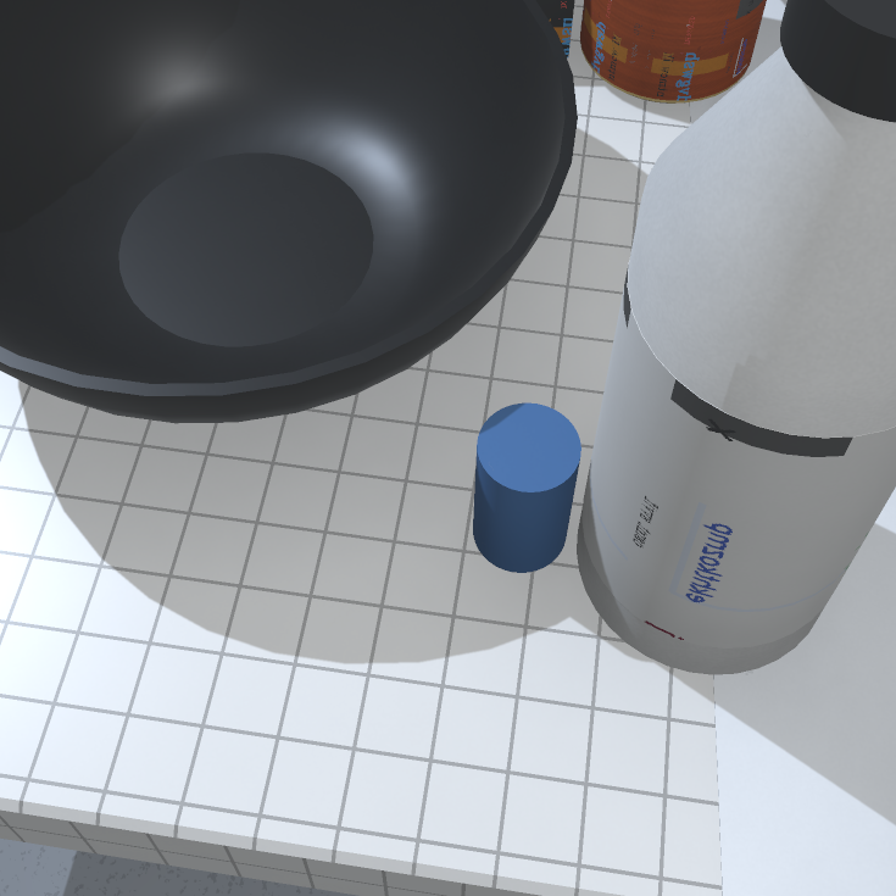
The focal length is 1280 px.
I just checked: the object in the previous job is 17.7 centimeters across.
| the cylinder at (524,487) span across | 2.1 centimeters |
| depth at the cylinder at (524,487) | 26.6 centimeters |
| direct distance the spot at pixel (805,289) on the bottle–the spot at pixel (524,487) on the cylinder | 9.8 centimeters |
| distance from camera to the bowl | 36.7 centimeters |
